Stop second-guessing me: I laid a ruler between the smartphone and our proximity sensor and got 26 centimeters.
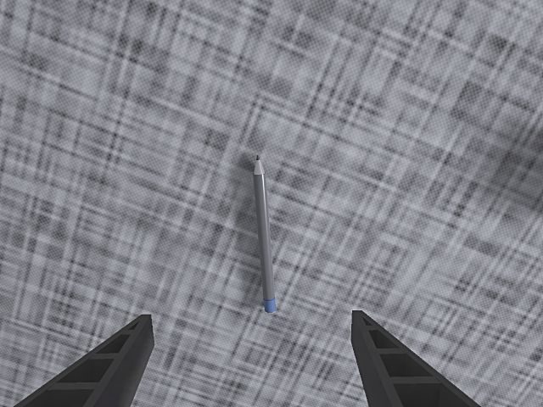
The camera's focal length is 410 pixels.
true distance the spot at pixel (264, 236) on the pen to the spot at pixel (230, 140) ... 7 centimeters.
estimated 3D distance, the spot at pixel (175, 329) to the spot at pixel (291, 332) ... 9 centimeters.
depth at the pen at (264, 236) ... 27 centimeters.
